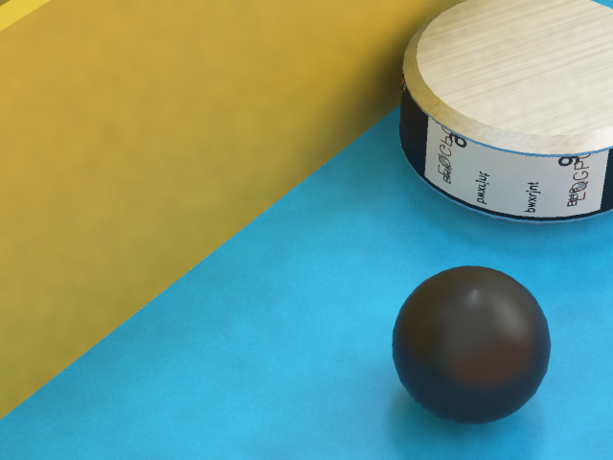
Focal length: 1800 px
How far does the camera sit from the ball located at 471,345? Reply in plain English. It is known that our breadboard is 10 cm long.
The depth is 46.6 cm.
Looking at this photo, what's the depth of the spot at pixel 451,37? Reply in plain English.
Maybe 57.2 cm.
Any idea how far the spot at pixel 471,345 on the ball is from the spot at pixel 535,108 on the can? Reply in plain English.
Close to 10.6 cm.
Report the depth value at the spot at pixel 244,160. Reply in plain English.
I'd say 53.9 cm.
